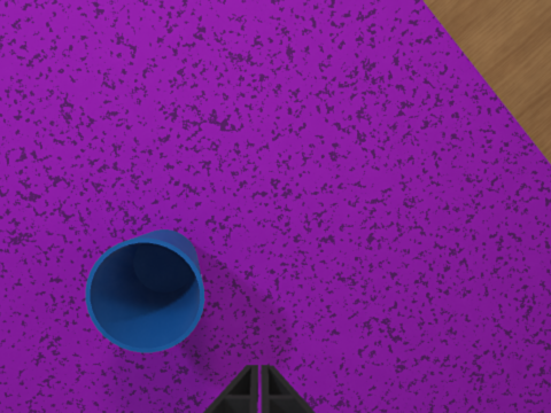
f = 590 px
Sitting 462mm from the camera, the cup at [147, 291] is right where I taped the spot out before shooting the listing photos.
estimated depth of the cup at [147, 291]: 462mm
